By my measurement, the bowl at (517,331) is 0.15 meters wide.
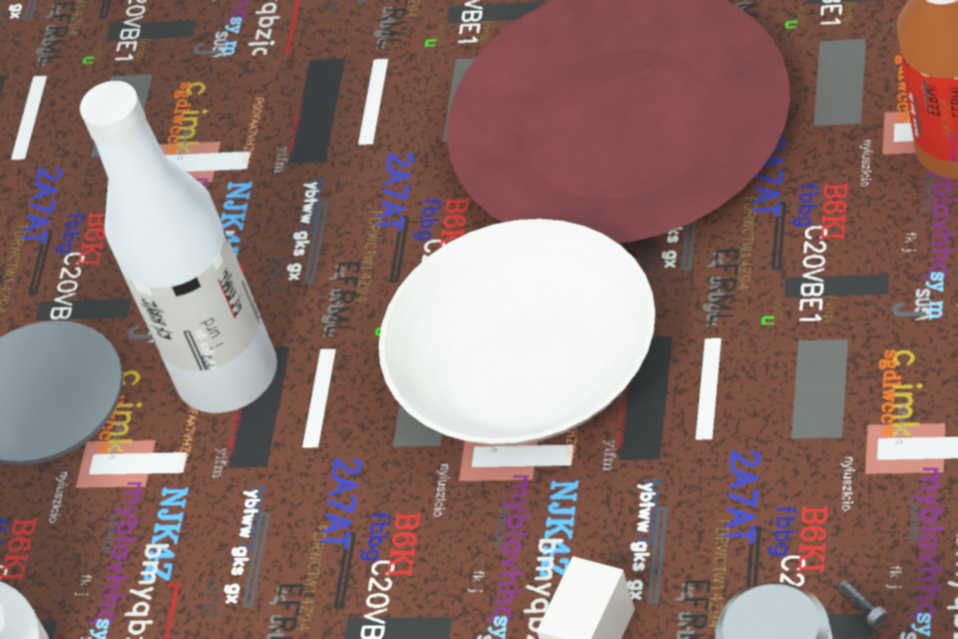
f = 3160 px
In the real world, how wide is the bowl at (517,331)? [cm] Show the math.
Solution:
Physical size ≈ 15.0 cm (given)
There's nothing to calculate: the width is 15.0 cm.
